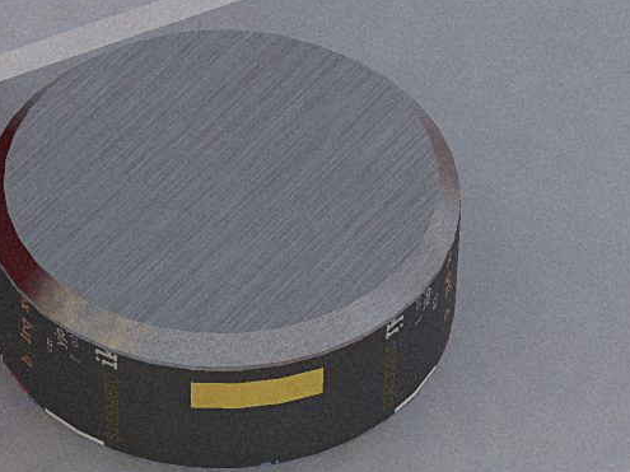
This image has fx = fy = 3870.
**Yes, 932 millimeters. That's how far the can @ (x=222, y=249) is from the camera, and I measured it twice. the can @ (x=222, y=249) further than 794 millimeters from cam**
Yes

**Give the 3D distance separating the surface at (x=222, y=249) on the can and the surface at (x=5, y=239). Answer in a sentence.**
A string stretched from the surface at (x=222, y=249) on the can to the surface at (x=5, y=239) would measure 53 millimeters.

